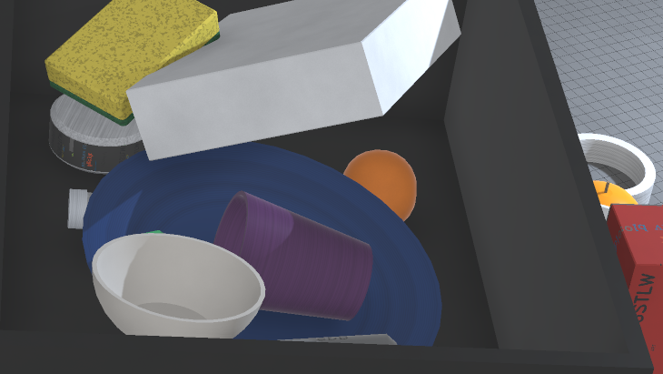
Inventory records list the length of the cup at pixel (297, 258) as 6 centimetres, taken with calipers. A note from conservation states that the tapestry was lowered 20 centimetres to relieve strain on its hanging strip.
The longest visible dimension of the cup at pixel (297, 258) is 6 centimetres.
